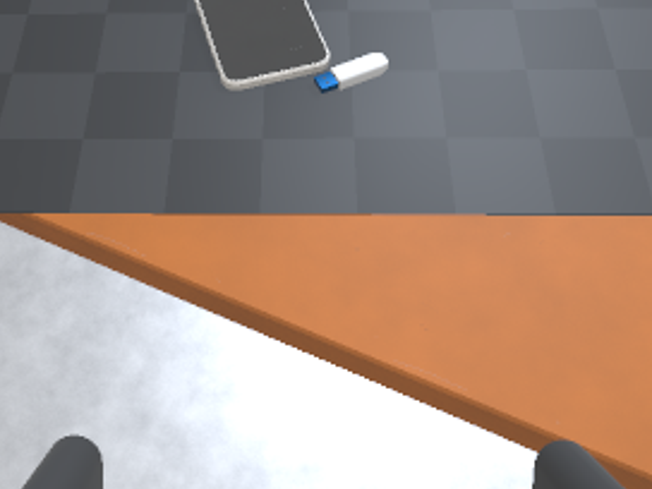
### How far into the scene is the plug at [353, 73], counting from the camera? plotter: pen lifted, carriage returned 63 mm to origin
469 mm

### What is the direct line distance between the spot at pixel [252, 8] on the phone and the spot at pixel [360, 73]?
94 mm

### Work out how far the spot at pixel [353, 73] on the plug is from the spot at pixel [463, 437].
774 mm

